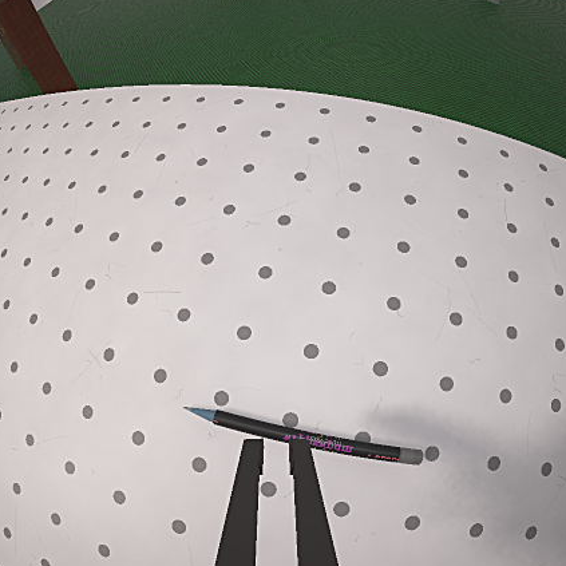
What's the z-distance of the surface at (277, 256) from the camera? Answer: 8.6 inches.
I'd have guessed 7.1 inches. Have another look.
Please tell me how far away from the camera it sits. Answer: 8.6 inches.
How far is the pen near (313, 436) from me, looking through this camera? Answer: 6.5 inches.
